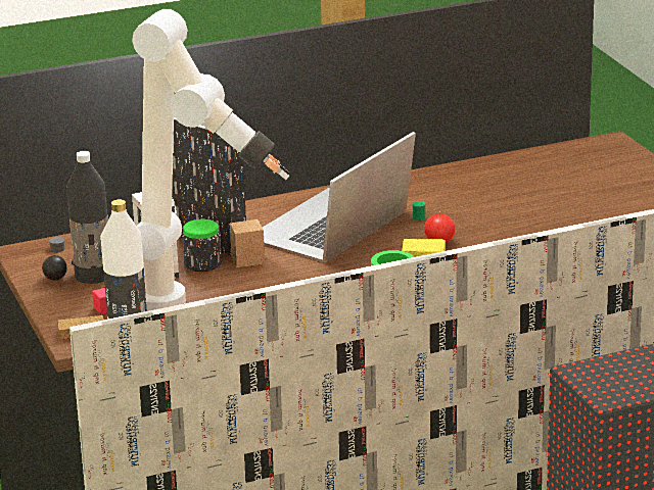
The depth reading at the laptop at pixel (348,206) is 4.6 m.
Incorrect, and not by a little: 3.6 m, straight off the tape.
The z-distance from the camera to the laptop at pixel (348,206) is 3.6 m.
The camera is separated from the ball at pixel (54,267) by 3.55 m.
